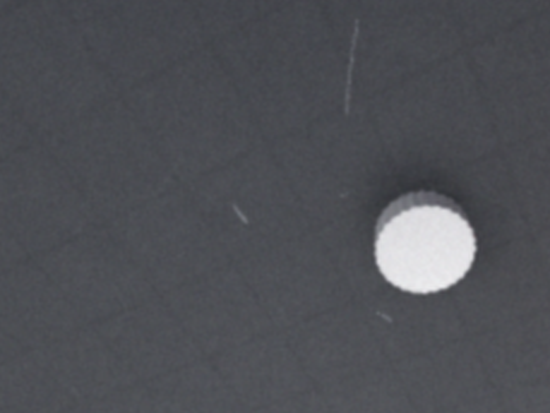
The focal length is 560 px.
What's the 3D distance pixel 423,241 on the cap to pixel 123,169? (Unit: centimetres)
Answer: 9.8 cm
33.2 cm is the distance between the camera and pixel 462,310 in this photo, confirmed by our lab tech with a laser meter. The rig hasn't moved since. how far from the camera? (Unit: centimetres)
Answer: 33.2 cm
